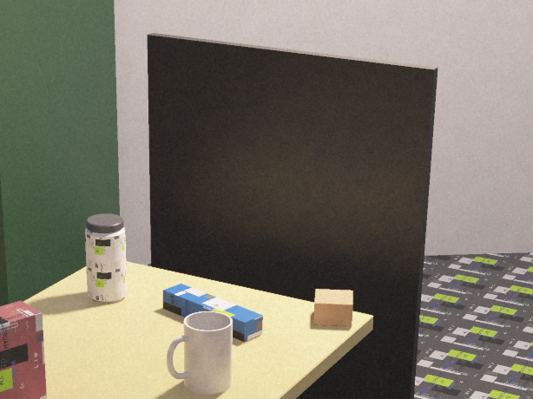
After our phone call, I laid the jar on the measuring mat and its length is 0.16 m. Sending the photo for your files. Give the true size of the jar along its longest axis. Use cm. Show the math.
Actual span ≈ 16.0 cm (as stated)
No estimate is needed, so the answer is 16.0 cm.
